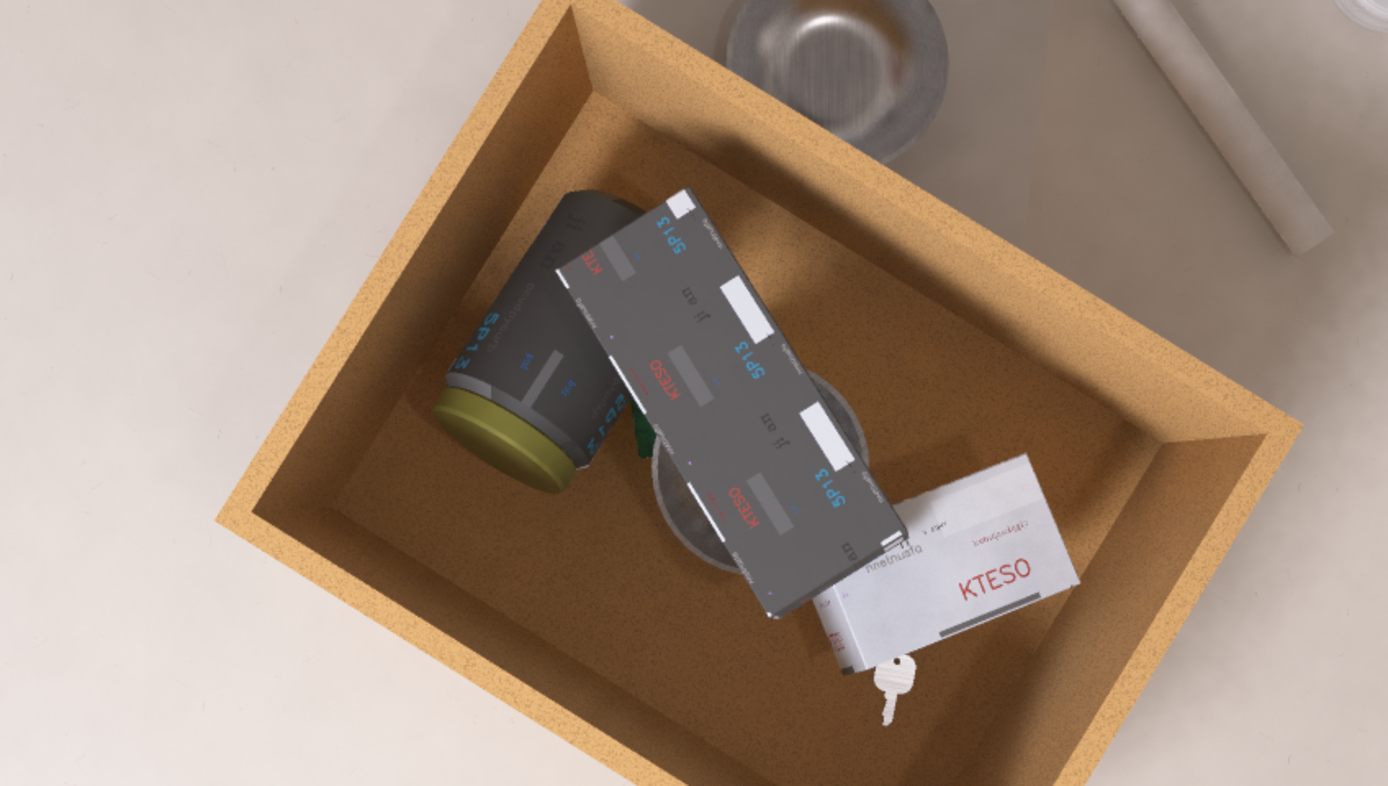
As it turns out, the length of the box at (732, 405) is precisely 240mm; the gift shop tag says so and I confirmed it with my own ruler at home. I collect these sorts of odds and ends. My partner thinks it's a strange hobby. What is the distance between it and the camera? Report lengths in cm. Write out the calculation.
True size ≈ 24.0 cm (given)
Edge pixels: (622, 227), (841, 579)
Apparent size = √((841 − 622)² + (579 − 227)²) = 415 px
Focal length ≈ 2120 px
Depth = focal length × true size / apparent size = 2120 × 24.0 / 415 = 122.6 cm
